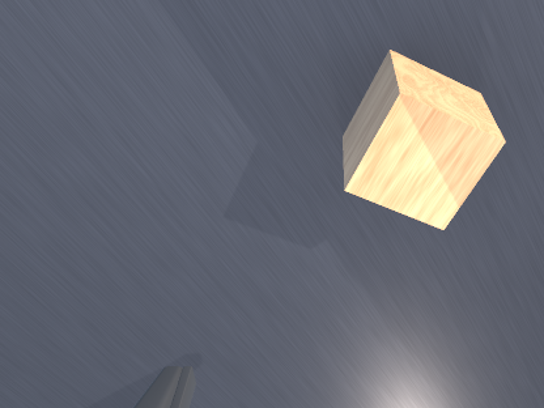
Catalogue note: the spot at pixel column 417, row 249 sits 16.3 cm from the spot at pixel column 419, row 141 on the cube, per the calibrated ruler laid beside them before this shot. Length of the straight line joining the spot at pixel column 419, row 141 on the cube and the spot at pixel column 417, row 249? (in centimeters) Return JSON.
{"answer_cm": 16.3}
